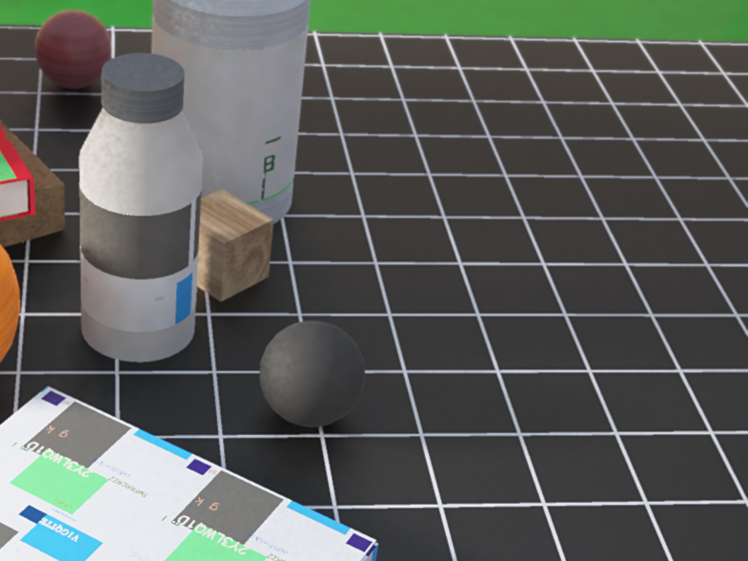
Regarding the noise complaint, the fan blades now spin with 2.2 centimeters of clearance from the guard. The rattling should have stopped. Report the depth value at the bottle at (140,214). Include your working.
Real size ≈ 12.1 cm
Endpoints: (141, 53), (141, 361)
Apparent size = 361 - 53 = 308 px
Focal length ≈ 1440 px
Depth = focal length · real size / apparent size = 1440 · 12.1 / 308 = 56.6 cm
